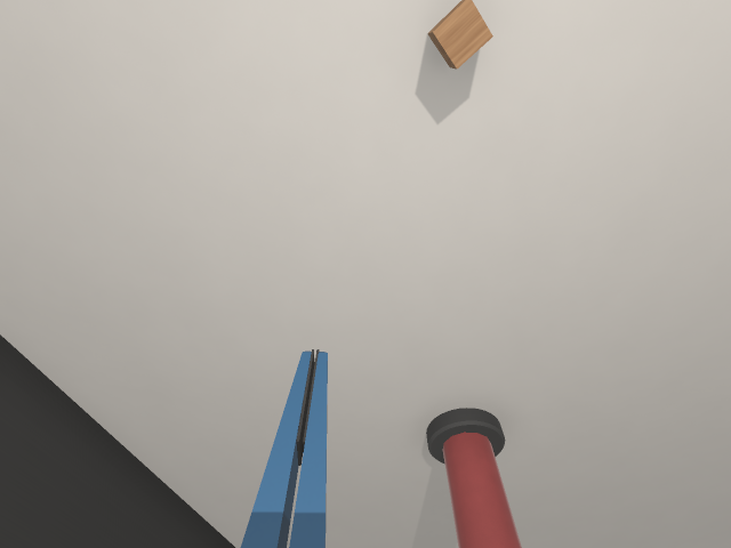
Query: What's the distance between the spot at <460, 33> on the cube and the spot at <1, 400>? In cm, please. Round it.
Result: 54 cm
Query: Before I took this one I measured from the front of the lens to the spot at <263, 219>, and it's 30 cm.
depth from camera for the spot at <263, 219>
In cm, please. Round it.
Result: 30 cm
